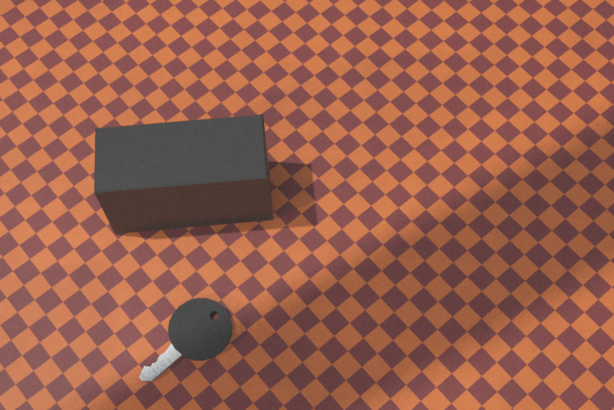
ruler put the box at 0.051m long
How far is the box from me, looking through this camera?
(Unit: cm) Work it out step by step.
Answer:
Physical size ≈ 5.1 cm, as given
Edge pixels: (94, 181), (268, 167)
Size in the image = √((268 − 94)² + (181 − 167)²) = 175 px
Focal length ≈ 900 px
Depth = focal length × physical size ÷ size in the image = 900 × 5.1 ÷ 175 = 26.2 cm
